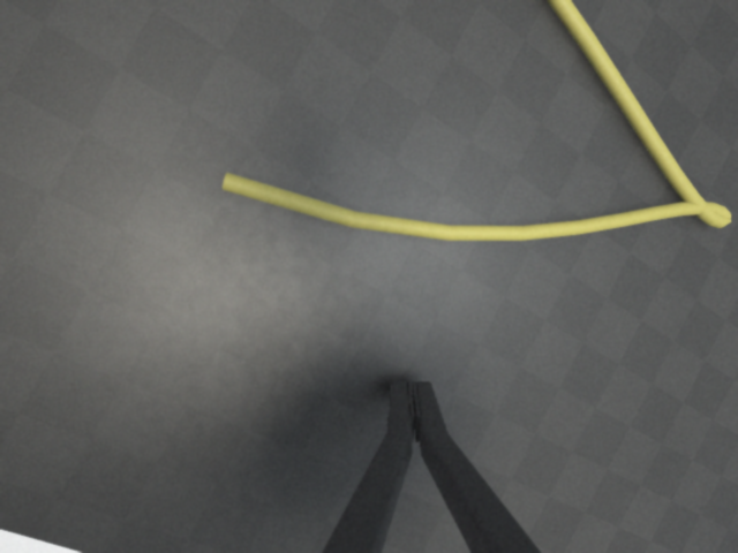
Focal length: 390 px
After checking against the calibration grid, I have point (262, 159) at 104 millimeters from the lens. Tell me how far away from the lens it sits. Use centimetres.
10.4

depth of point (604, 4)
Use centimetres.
12.2

